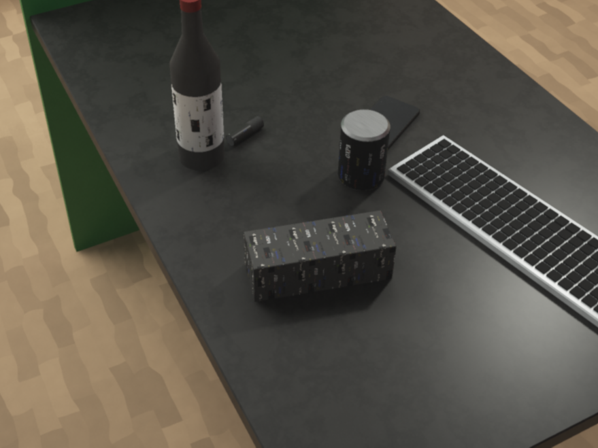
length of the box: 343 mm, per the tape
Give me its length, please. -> 343 mm.
